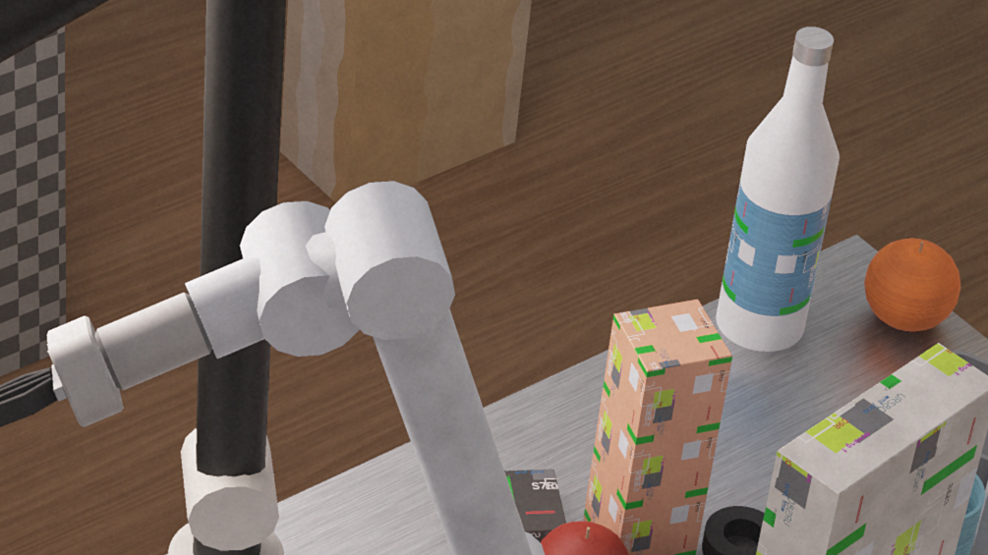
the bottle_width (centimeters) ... 8
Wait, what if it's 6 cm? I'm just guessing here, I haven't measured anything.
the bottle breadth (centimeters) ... 8
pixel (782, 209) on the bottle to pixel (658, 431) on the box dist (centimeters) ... 30
